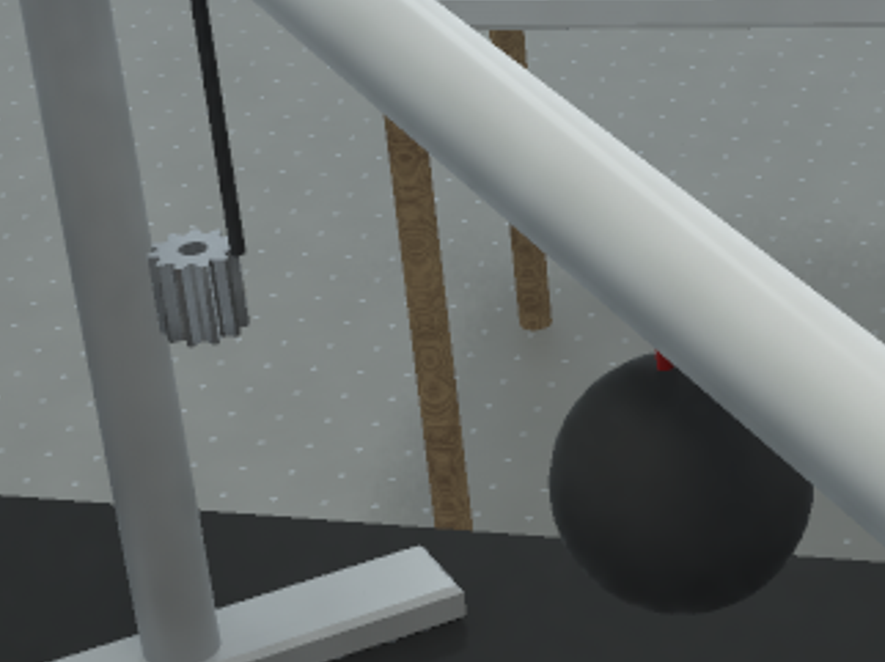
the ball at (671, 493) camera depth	46.6 centimetres
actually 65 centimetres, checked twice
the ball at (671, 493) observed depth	65 centimetres
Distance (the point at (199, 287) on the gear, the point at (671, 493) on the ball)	33.9 centimetres
